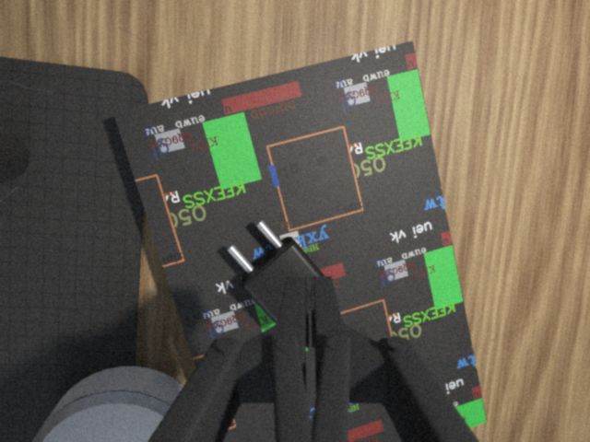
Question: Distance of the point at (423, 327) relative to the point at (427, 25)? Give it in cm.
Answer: About 17.2 centimeters.

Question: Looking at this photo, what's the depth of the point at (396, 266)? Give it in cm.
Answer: About 24.1 centimeters.

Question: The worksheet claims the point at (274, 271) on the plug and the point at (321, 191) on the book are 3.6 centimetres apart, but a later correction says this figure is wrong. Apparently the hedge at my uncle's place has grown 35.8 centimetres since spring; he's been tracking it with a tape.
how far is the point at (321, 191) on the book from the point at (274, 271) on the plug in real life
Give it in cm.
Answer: About 5 centimeters.

